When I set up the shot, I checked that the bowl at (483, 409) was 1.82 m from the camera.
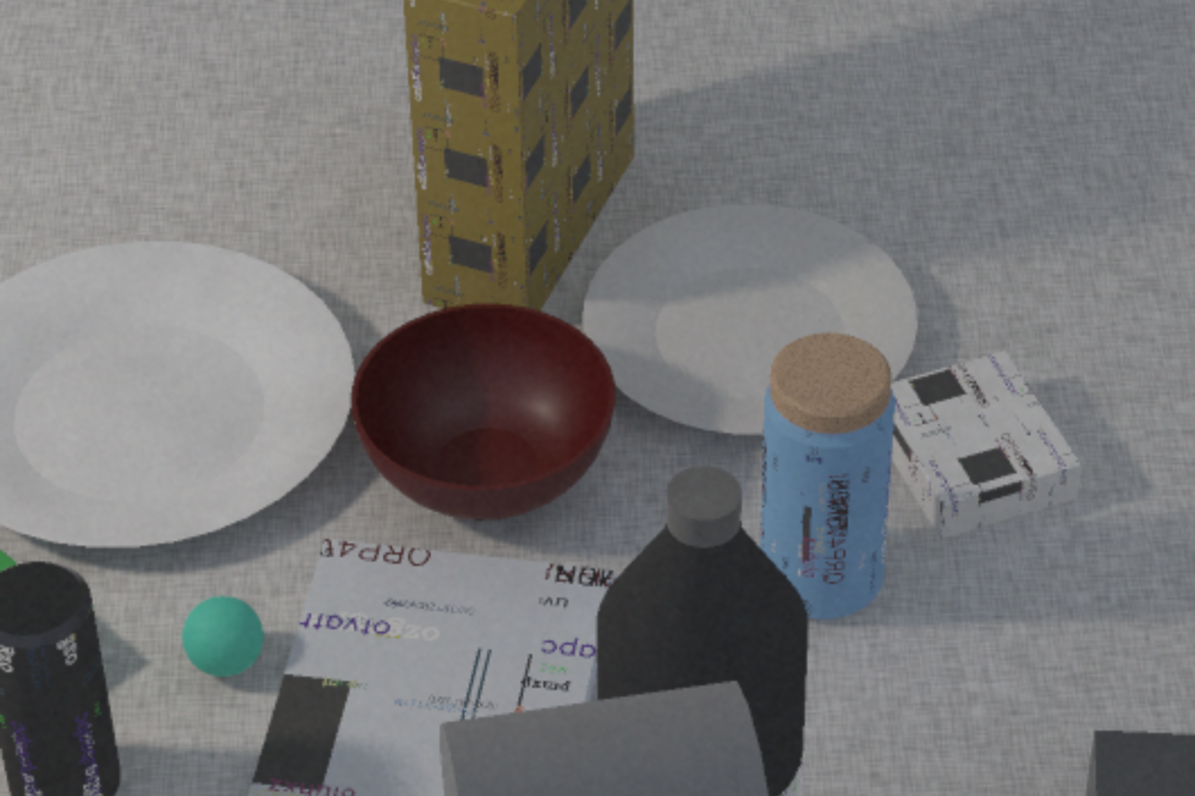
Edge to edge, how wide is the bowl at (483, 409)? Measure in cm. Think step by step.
Distance ≈ 182.0 cm (as stated)
Edge pixels: (352, 412), (612, 412)
Size in pixels = 612 - 352 = 260 px
Focal length ≈ 3550 px
Physical size = distance · size in pixels / focal length = 182.0 · 260 / 3550 = 13.3 cm
